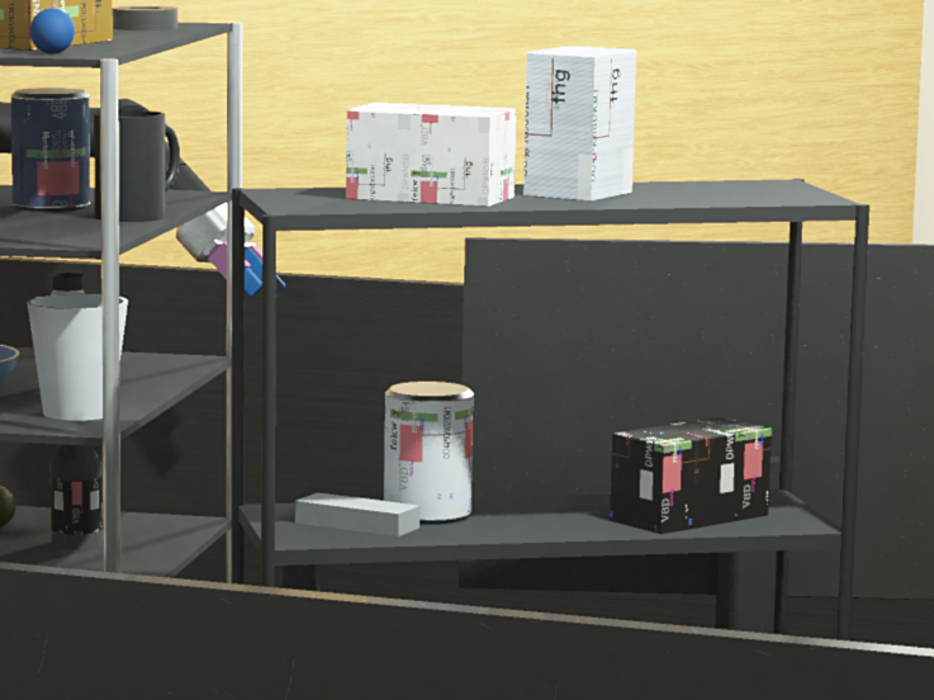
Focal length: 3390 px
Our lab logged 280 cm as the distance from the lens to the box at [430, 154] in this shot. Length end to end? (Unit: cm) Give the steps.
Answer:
Depth = 280.0 cm (given)
Endpoints: (346, 151), (513, 158)
Apparent size = sqrt((513 - 346)**2 + (158 - 151)**2) = 167 px
Physical size = depth * apparent size / focal length = 280.0 * 167 / 3390 = 13.8 cm
